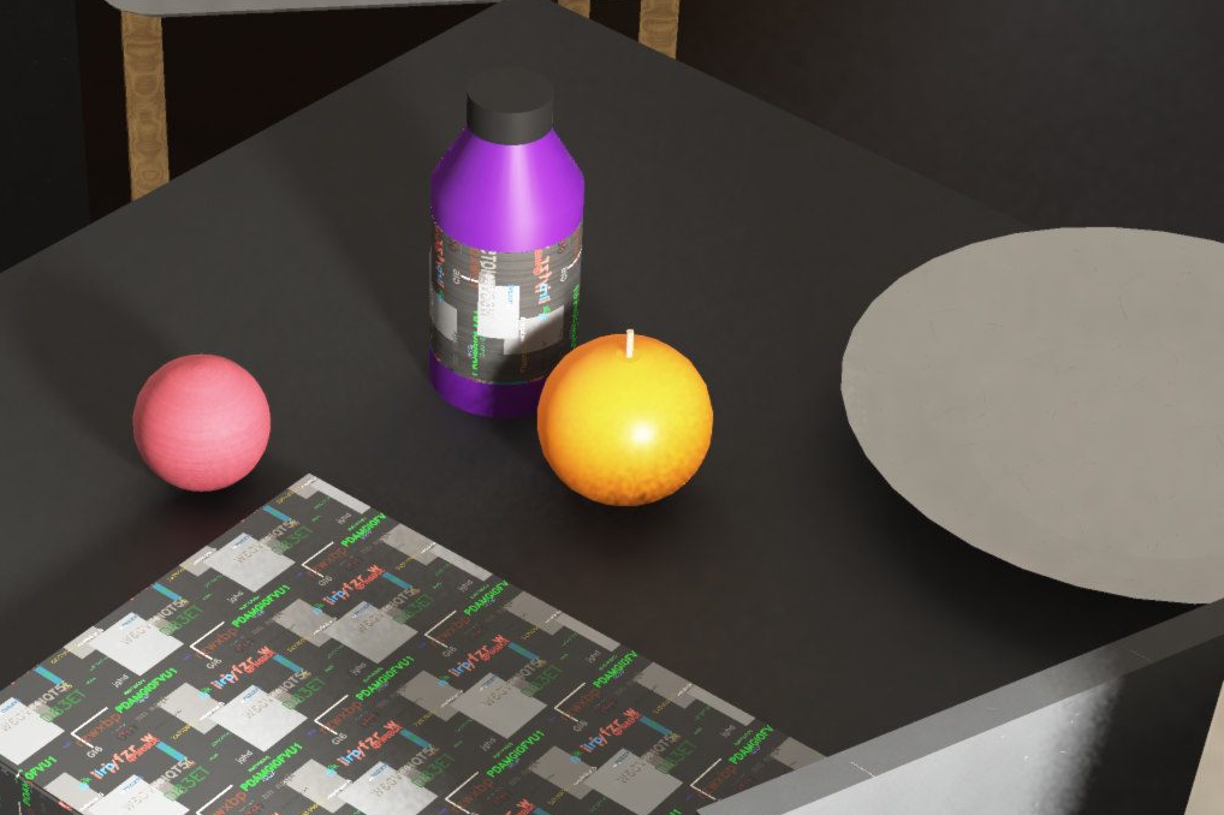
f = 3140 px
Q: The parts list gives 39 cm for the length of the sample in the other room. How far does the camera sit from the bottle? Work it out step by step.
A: True span ≈ 12.9 cm
Edge pixels: (504, 416), (509, 68)
Span in pixels = √((509 - 504)² + (416 - 68)²) = 348 px
Distance = focal length · true span / span in pixels = 3140 · 12.9 / 348 = 116.4 cm
